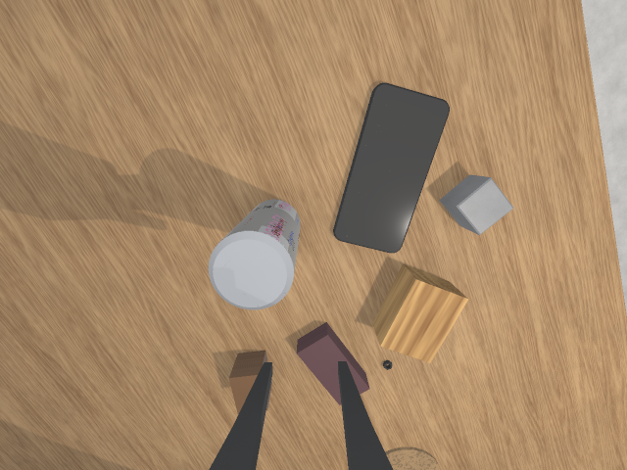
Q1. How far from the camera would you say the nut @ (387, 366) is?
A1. 13.8 inches.

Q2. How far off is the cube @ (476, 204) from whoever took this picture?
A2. 10.3 inches.

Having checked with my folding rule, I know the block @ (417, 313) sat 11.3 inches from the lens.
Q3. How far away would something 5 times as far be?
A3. 56.5 inches.

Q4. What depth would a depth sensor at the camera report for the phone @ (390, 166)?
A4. 11 inches.

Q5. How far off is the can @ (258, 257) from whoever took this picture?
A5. 6.7 inches.

